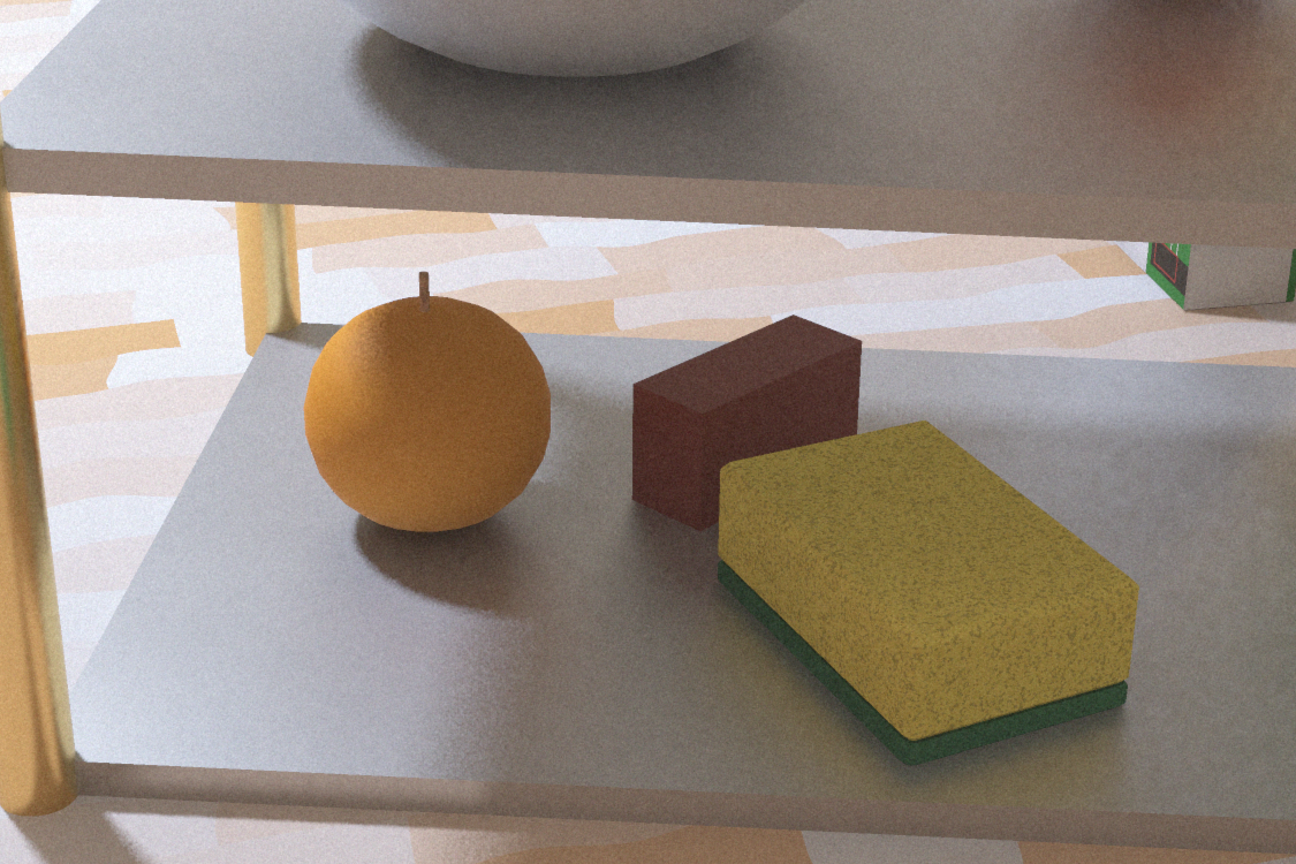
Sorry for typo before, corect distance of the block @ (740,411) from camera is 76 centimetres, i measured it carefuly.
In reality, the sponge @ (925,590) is 8 centimetres wide.
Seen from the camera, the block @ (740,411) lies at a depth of 76 centimetres.
